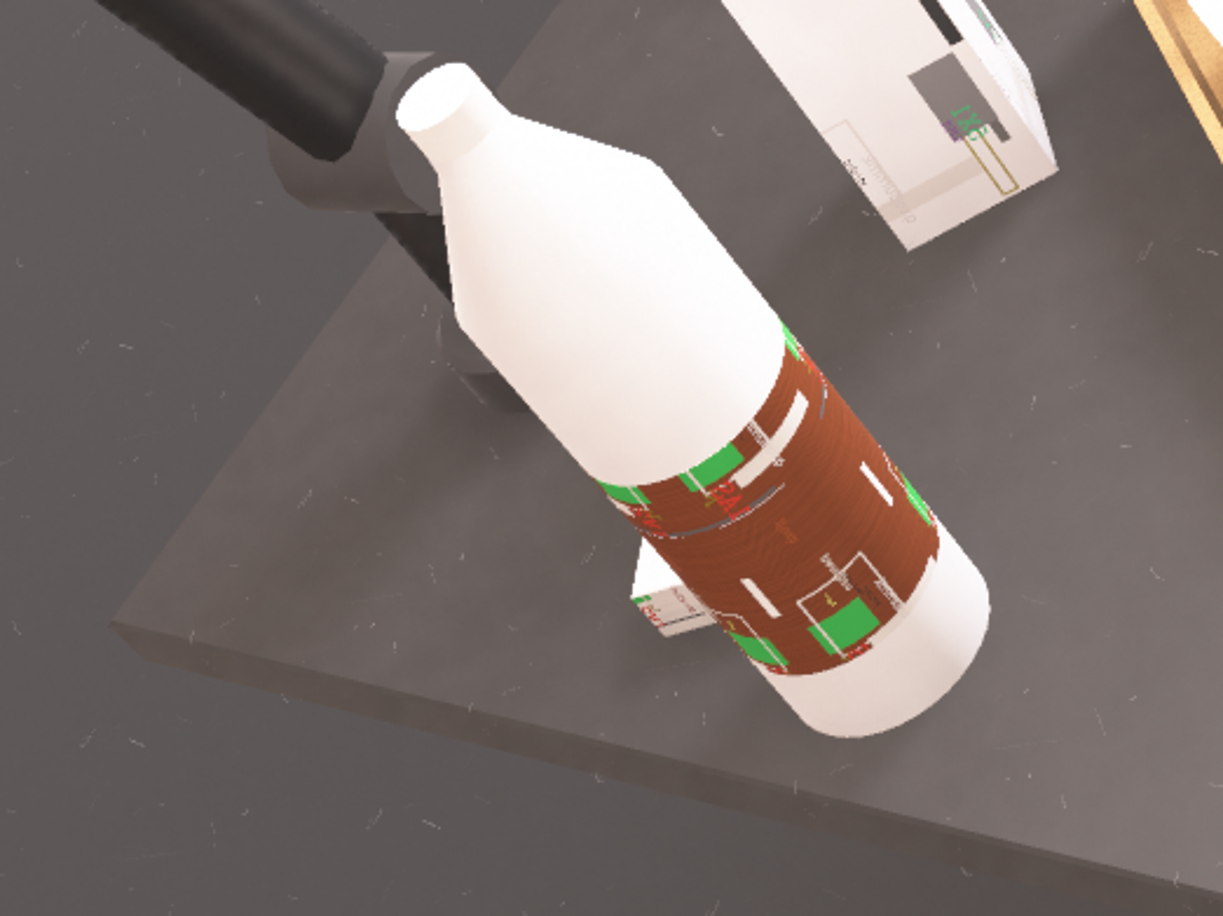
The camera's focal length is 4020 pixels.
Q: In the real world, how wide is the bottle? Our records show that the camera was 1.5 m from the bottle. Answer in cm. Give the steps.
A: Distance = 150.0 cm (given)
Edges: (586, 469), (772, 309)
Size in pixels = √((772 − 586)² + (469 − 309)²) = 245 px
Actual size = distance × size in pixels ÷ focal length = 150.0 × 245 ÷ 4020 = 9.1 cm
